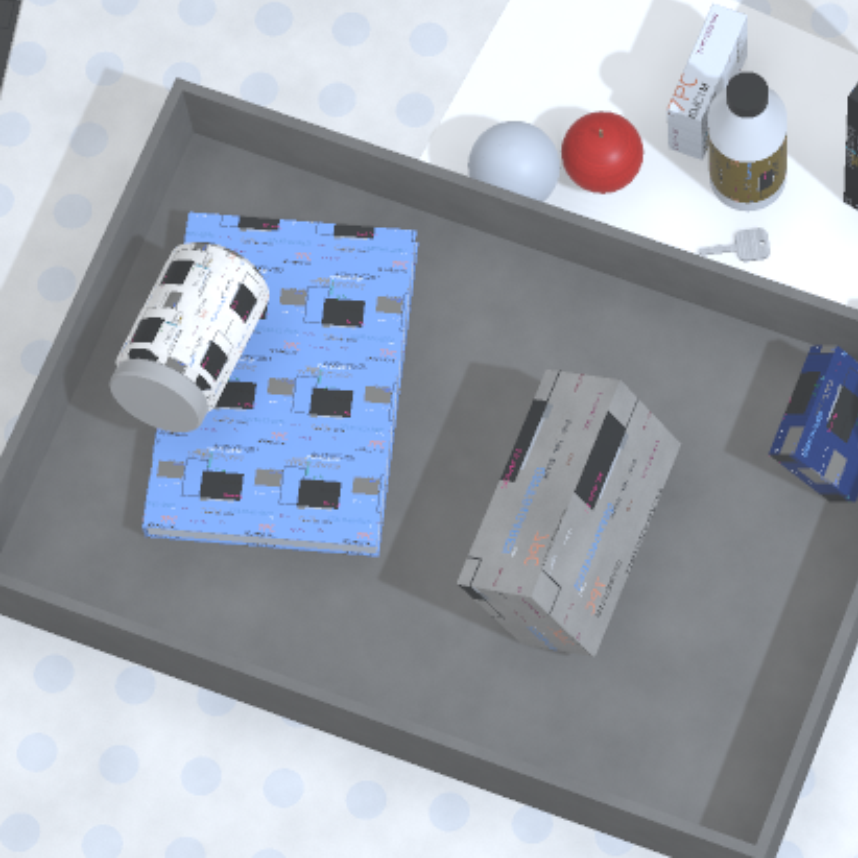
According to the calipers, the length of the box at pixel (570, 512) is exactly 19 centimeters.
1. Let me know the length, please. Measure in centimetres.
19 centimeters.
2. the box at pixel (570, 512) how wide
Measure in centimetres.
11 centimeters.
